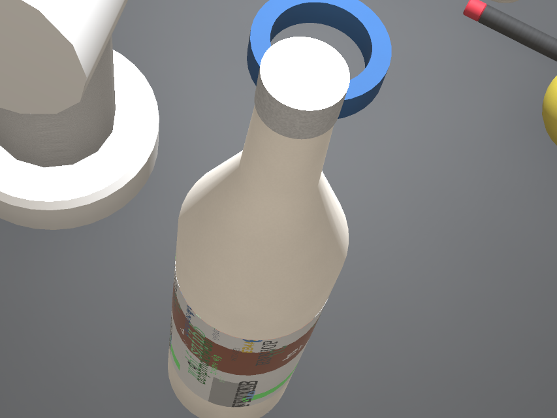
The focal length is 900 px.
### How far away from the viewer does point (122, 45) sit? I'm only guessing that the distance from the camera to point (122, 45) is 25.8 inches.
26.1 inches

